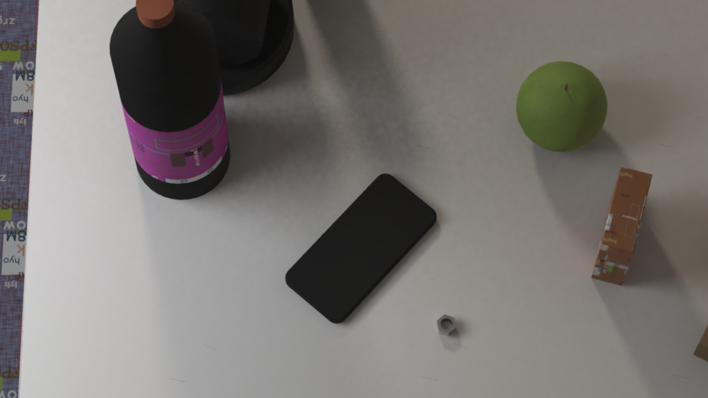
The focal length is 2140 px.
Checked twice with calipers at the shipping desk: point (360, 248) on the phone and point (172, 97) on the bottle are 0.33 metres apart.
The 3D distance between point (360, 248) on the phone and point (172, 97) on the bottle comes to 0.33 metres.
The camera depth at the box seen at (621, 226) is 2.27 metres.
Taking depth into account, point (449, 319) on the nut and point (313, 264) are 0.16 metres apart.
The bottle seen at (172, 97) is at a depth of 2.13 metres.
